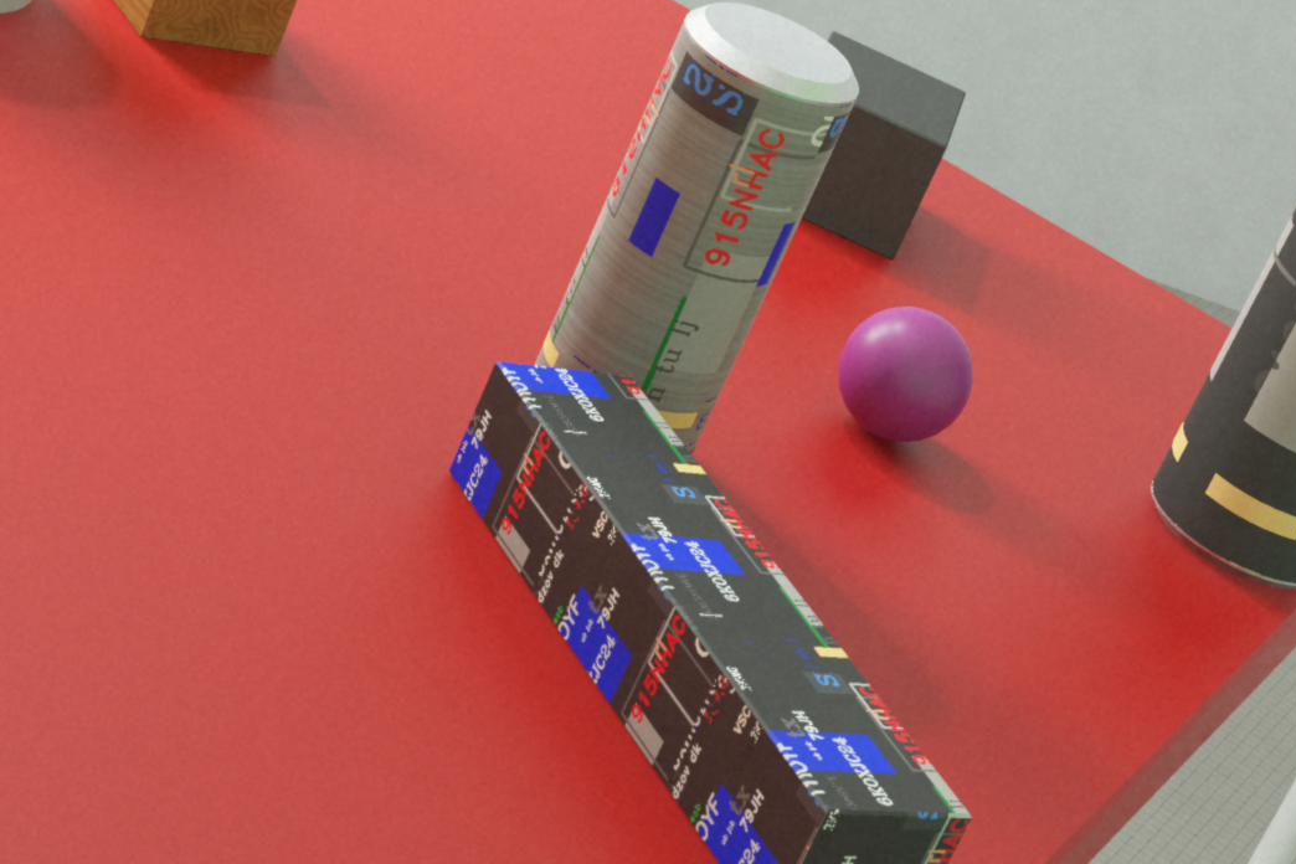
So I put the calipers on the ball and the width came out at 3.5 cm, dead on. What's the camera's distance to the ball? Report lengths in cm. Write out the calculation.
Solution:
Actual span ≈ 3.5 cm (given)
Edges: (838, 374), (972, 374)
Span in the image = 972 - 838 = 134 px
Focal length ≈ 3650 px
Distance = focal length × actual span / span in the image = 3650 × 3.5 / 134 = 95.3 cm
